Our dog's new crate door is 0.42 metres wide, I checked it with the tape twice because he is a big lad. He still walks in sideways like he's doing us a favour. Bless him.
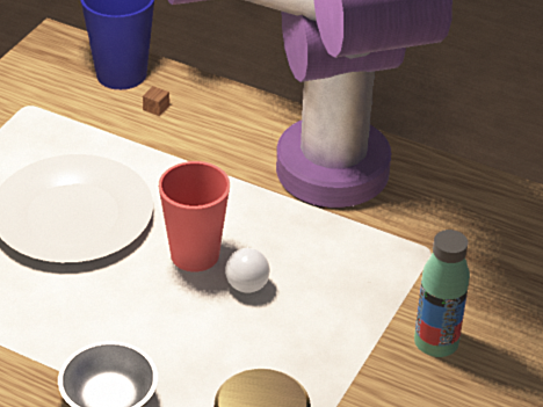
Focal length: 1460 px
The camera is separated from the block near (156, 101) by 1.62 metres.
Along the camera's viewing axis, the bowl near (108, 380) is 1.34 metres out.
